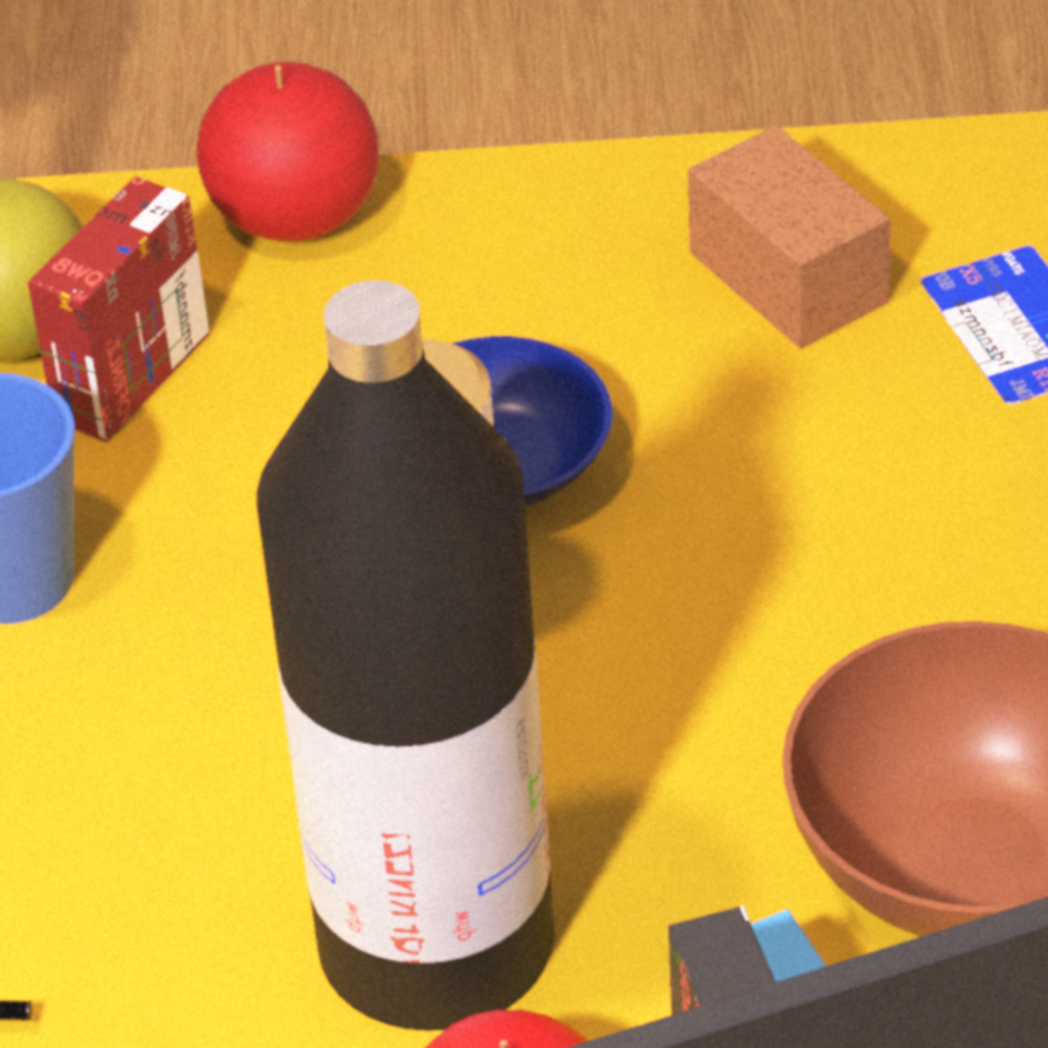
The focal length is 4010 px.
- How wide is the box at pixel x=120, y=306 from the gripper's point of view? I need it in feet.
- About 0.3 feet.
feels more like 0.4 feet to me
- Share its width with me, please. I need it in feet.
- About 0.3 feet.
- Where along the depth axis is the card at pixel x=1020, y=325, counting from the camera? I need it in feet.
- About 5.6 feet.
